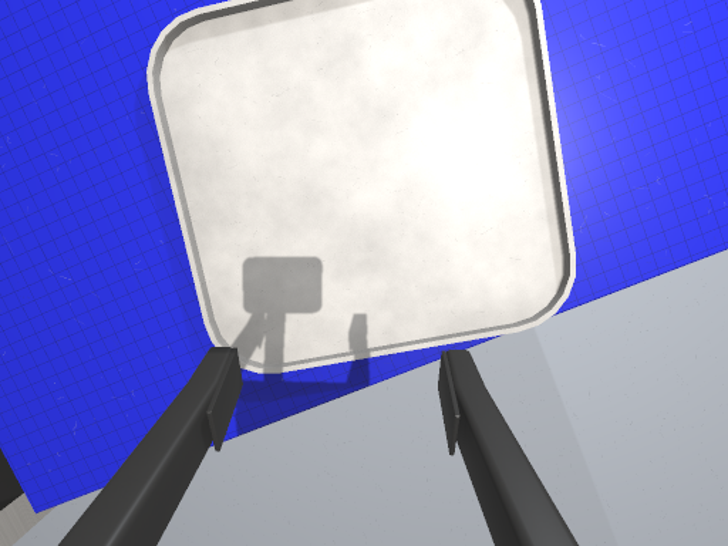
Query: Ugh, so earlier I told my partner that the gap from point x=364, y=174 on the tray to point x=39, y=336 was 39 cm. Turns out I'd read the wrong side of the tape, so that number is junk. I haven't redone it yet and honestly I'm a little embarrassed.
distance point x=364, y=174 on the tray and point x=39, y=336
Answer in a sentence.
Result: Going straight from point x=364, y=174 on the tray to point x=39, y=336 covers 34 cm.
